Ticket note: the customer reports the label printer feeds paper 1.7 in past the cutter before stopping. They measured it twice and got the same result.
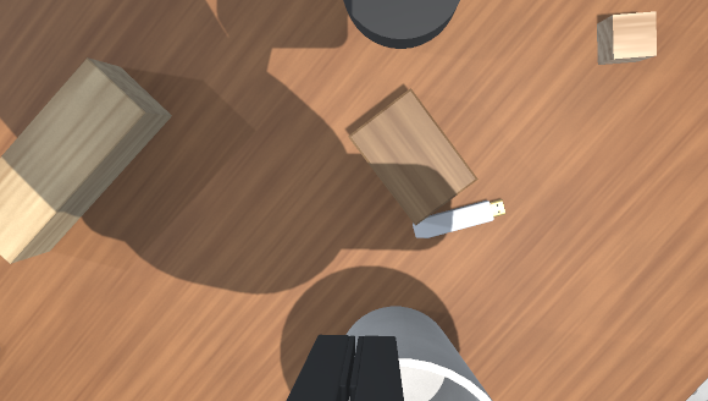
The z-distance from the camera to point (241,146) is 11.4 in.
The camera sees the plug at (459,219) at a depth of 11 in.
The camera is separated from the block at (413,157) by 10.2 in.
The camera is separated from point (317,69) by 11.1 in.
